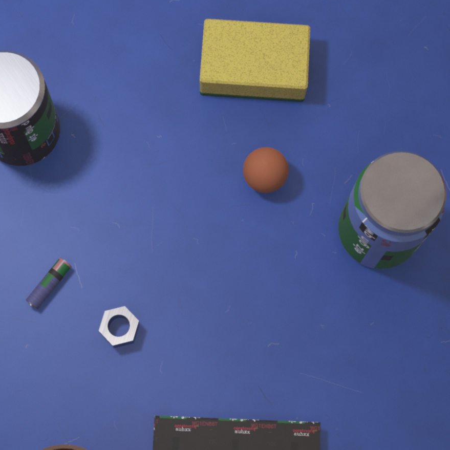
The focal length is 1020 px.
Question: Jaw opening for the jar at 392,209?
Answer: 3 inches

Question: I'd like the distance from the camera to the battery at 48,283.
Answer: 37 inches

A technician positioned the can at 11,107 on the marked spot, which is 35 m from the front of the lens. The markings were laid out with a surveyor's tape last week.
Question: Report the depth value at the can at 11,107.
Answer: It looks closer to 35 inches, so I'd double-check that 35 m.

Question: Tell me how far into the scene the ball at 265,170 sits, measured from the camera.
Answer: 37 inches

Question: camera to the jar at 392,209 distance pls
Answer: 33 inches

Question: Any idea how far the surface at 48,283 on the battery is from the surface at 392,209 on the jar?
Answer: 13 inches

